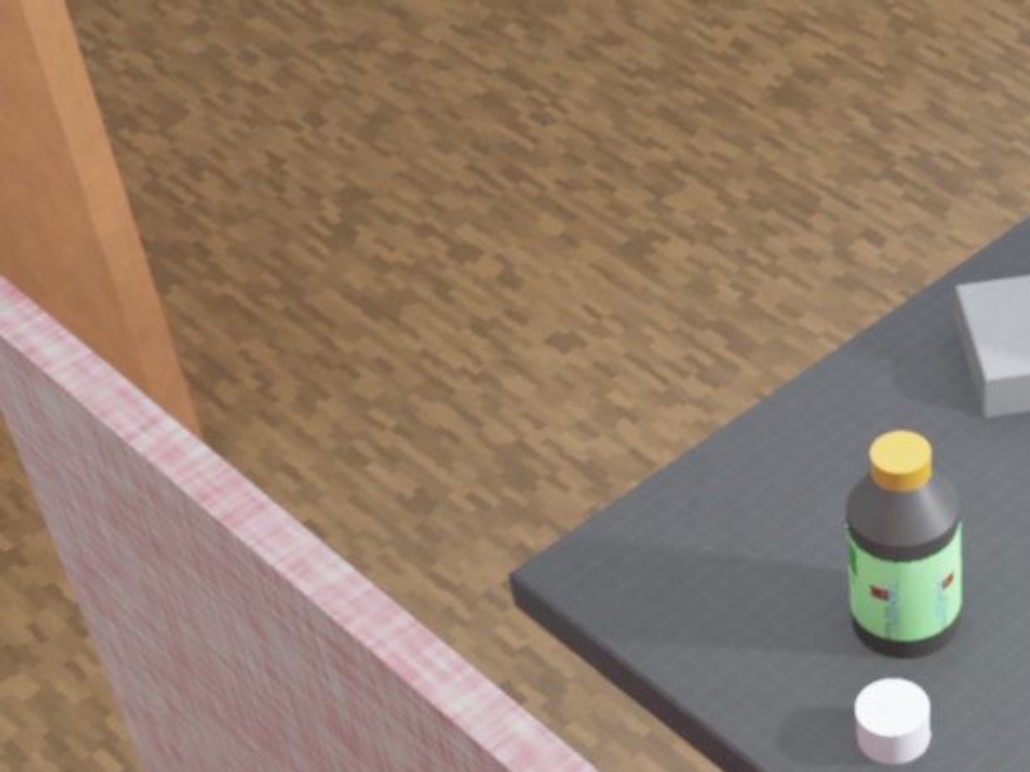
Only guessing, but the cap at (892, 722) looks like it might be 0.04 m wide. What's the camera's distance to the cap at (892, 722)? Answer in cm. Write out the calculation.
Physical span ≈ 3.6 cm
Edge pixels: (857, 721), (928, 721)
Span in the image = 928 − 857 = 71 px
Focal length ≈ 2410 px
Depth = focal length × physical span / span in the image = 2410 × 3.6 / 71 = 122.2 cm
